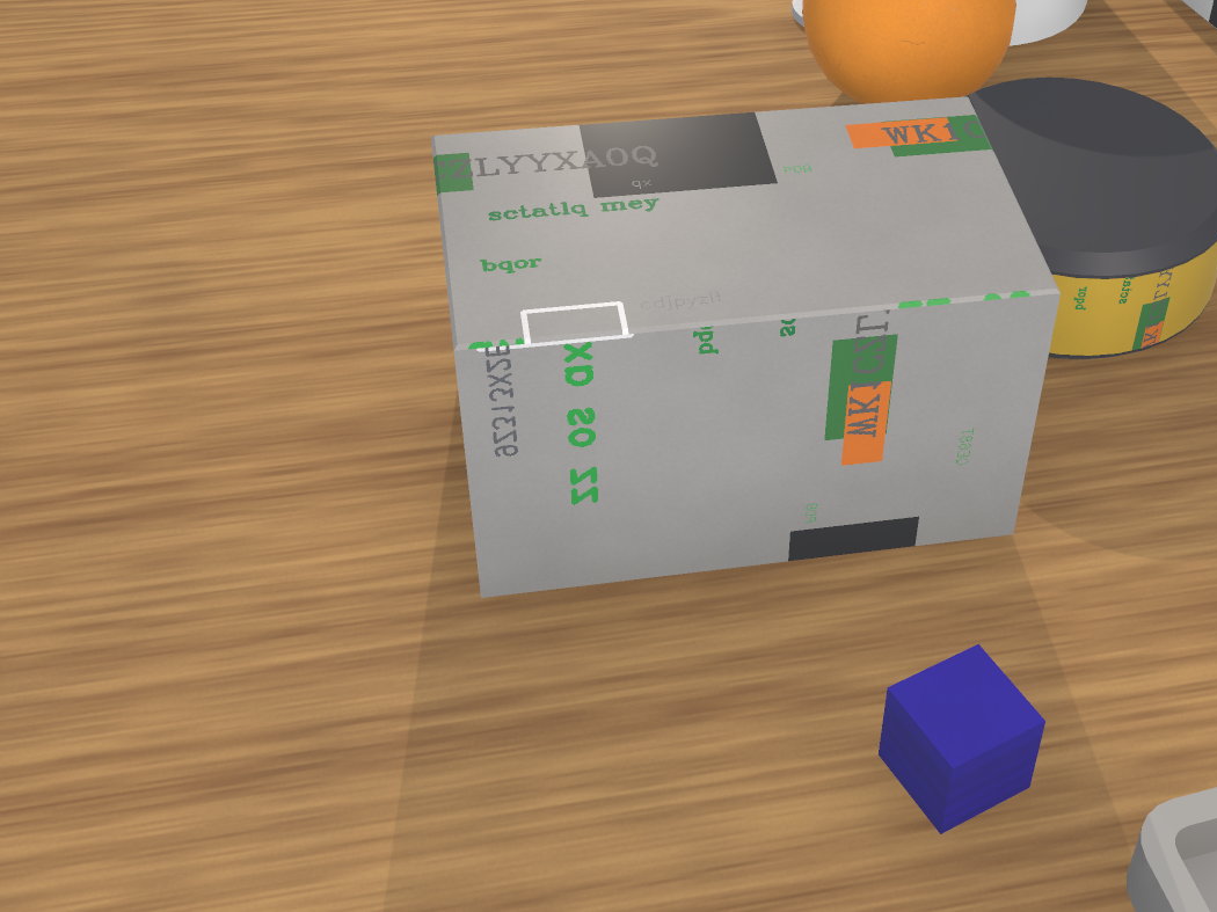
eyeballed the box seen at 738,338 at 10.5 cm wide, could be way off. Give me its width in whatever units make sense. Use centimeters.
12.3 cm
